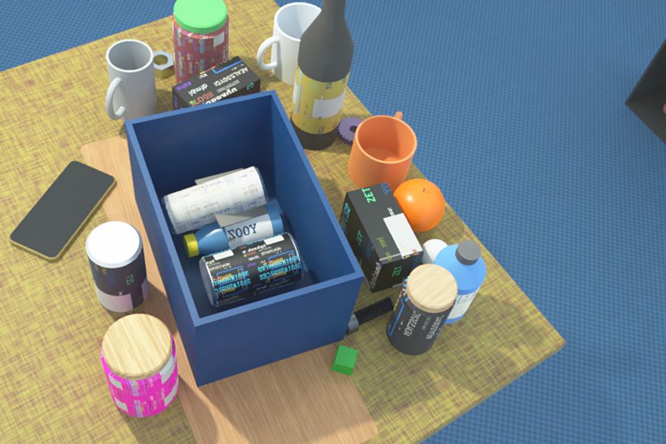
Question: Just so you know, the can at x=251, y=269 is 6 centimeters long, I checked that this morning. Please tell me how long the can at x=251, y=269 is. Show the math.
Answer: Real span = 6.0 cm (from the question)
There's nothing to calculate: the length is 6.0 cm.
